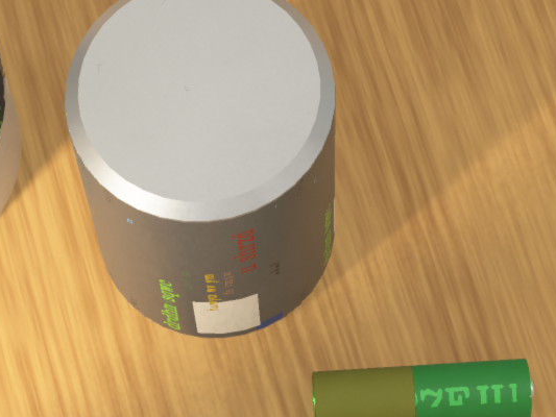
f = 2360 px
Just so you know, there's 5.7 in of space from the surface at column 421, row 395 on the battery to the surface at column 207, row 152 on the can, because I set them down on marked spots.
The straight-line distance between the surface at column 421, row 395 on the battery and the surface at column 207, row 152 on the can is 5.7 in.
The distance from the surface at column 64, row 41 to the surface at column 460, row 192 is 6.7 in.
